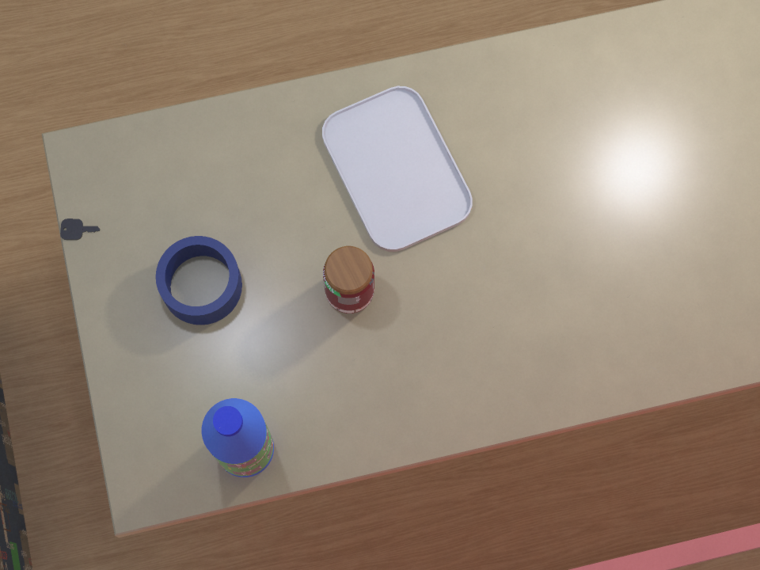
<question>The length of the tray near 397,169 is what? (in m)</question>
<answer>0.2 m</answer>
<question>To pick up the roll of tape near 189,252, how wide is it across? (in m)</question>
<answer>0.1 m</answer>
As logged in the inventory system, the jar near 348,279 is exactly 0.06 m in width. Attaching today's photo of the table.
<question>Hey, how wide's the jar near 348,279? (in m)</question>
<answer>0.06 m</answer>
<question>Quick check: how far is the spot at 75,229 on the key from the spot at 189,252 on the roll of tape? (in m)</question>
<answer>0.16 m</answer>
